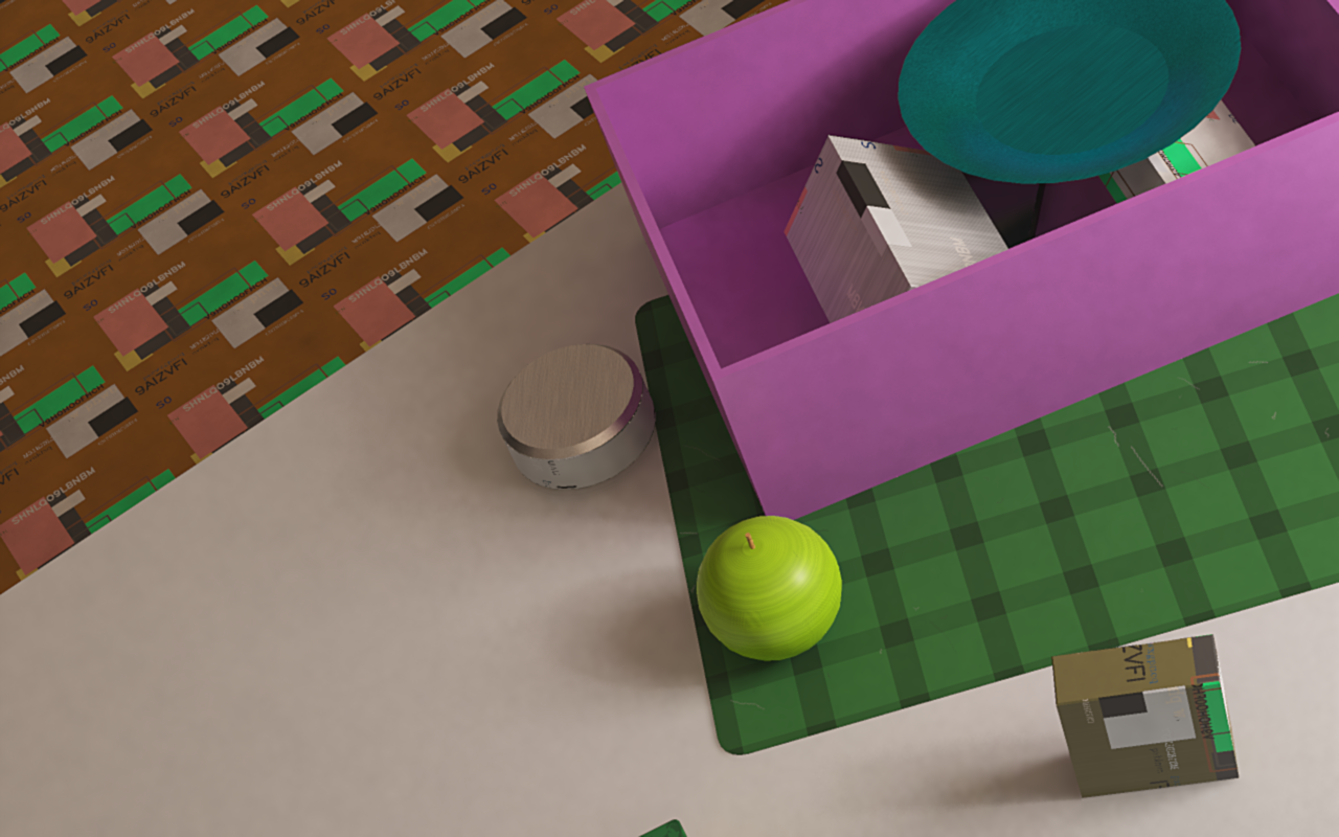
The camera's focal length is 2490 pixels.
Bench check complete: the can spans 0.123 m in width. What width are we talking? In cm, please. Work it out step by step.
True size = 12.3 cm (given)
Answer: 12.3 cm
